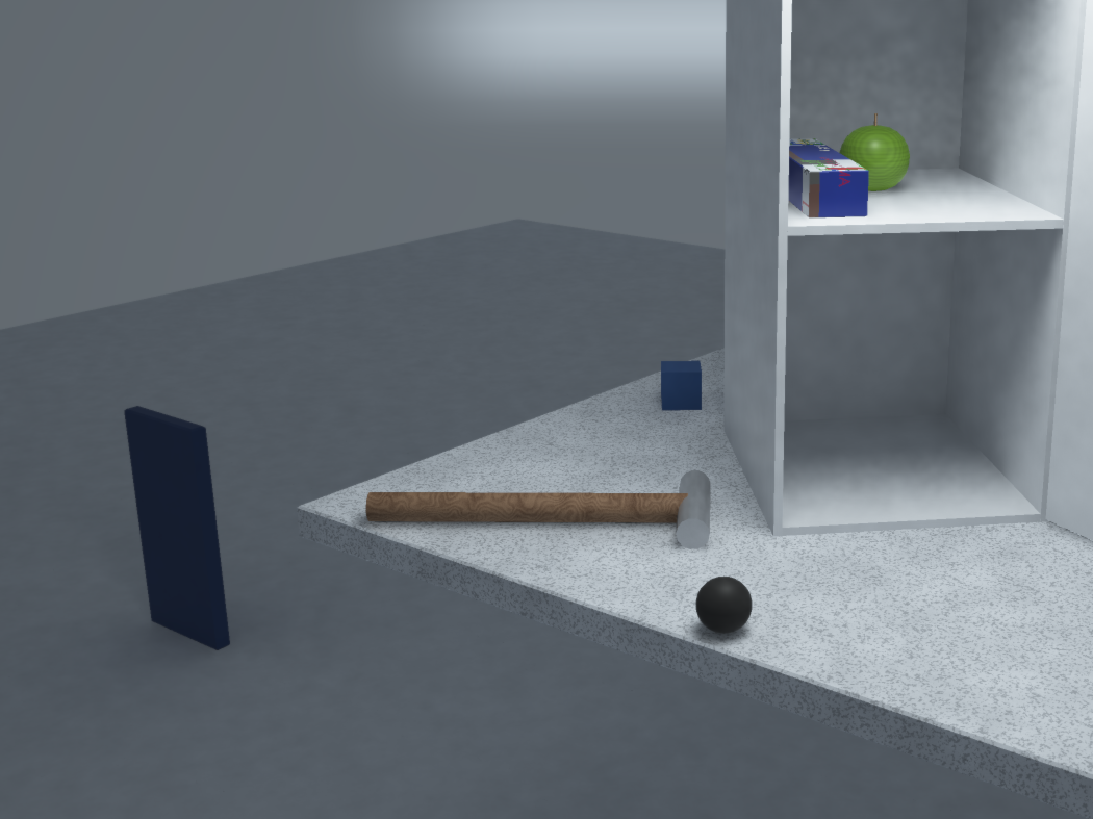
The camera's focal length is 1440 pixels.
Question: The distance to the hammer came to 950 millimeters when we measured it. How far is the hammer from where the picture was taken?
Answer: The camera is 950 millimeters from the hammer.

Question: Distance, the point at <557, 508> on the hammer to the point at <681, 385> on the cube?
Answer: I get 264 millimeters.

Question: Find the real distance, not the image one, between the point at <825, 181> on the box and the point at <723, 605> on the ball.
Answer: Straight line: 279 millimeters.

